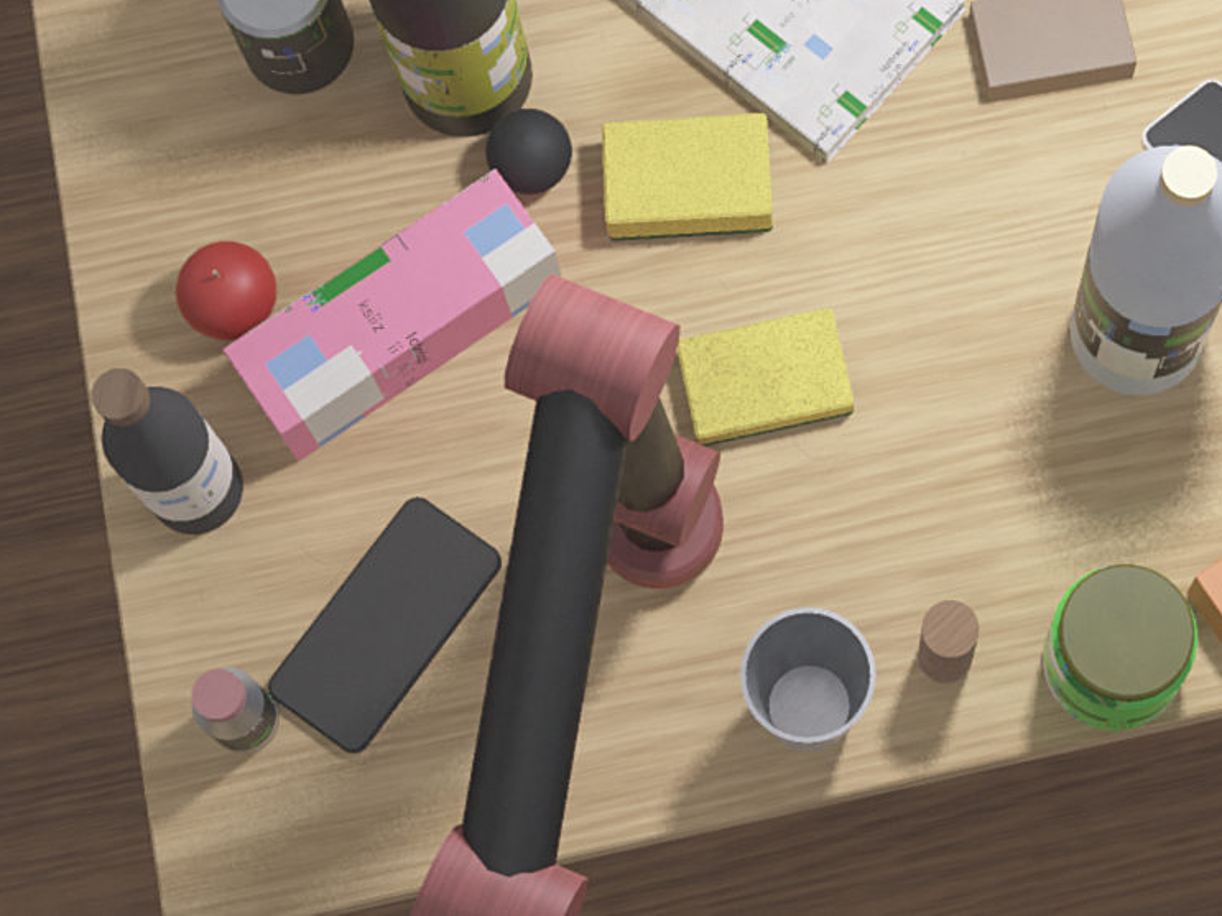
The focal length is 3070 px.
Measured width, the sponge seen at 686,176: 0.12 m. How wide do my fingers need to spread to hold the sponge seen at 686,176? 0.12 m
